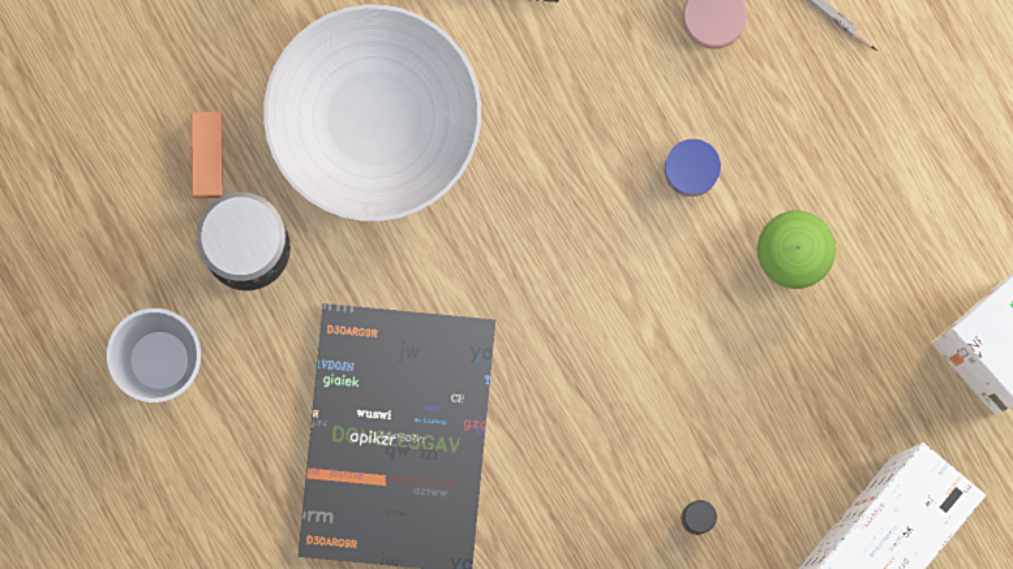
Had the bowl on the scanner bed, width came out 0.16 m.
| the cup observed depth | 3.9 m |
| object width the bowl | 0.16 m |
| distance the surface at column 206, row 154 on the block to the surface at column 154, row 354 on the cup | 0.15 m |
